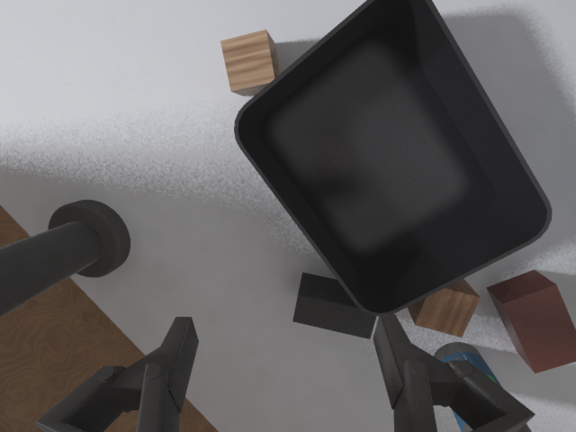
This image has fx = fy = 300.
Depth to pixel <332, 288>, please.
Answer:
approximately 0.306 metres
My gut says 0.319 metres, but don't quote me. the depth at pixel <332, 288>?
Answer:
approximately 0.306 metres
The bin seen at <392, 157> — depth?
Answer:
approximately 0.282 metres
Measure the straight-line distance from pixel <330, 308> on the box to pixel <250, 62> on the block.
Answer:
approximately 0.227 metres
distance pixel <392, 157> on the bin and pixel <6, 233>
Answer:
approximately 0.591 metres
